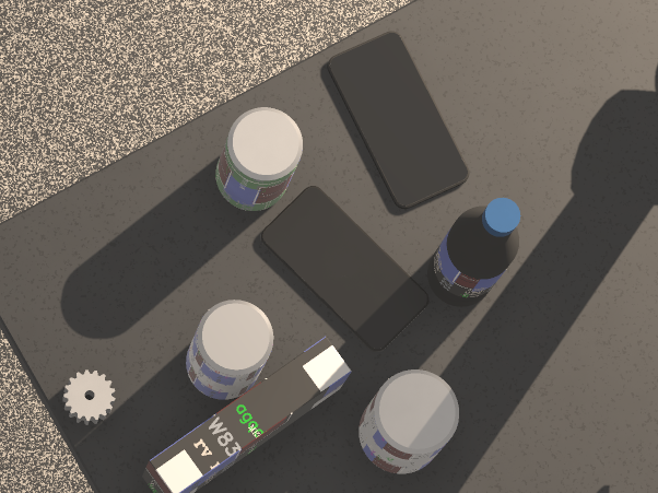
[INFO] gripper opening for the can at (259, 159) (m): 0.06
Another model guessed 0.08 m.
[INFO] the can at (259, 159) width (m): 0.06
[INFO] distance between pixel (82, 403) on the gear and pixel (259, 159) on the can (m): 0.27
